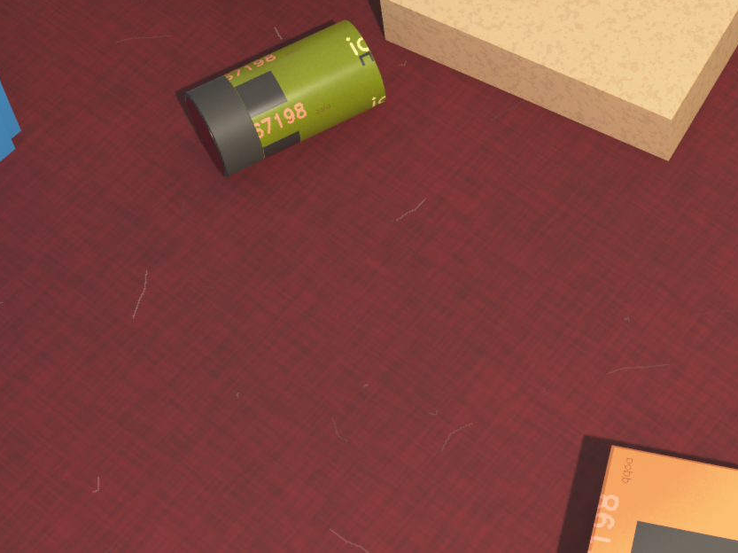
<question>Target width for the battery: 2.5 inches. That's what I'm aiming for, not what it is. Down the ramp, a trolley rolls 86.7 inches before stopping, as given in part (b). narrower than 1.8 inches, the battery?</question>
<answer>Yep.</answer>
